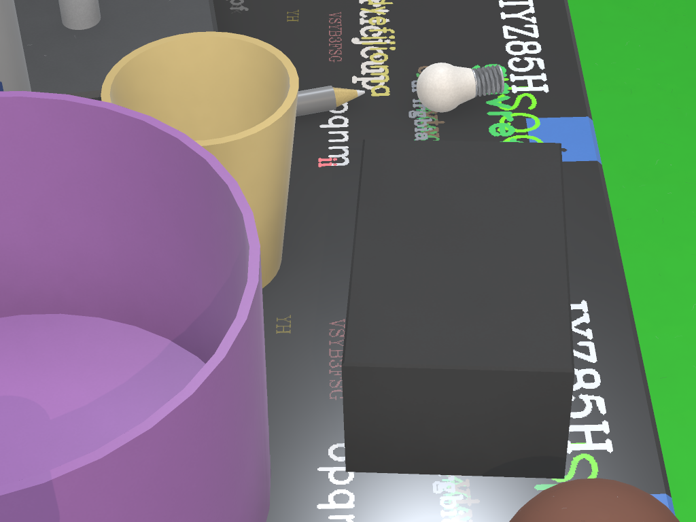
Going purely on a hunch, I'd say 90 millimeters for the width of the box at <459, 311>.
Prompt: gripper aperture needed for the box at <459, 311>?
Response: ~68 millimeters

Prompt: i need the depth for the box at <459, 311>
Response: ~487 millimeters

